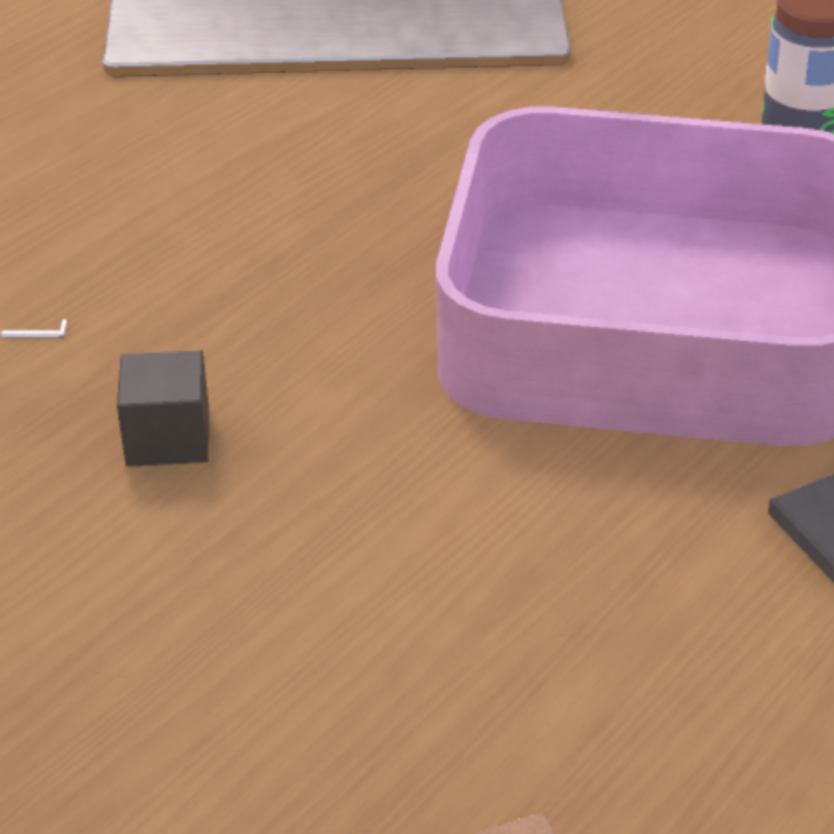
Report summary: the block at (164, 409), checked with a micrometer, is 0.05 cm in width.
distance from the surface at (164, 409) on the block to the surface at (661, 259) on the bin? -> About 0.358 m.
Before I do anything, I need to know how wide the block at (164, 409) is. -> I think there's been a mix-up: it looks like 0.05 m, not 0.05 cm.
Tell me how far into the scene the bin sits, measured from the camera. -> Estimated at 1.342 m.
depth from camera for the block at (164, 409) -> 1.154 m.
